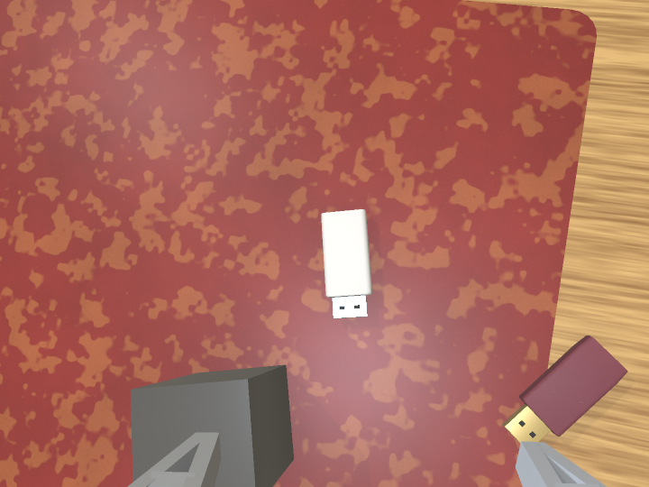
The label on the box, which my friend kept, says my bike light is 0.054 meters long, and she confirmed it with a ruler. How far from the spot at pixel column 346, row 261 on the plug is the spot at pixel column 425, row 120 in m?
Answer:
Approx. 0.073 meters
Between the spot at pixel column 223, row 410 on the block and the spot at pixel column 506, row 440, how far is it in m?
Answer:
Approx. 0.111 meters
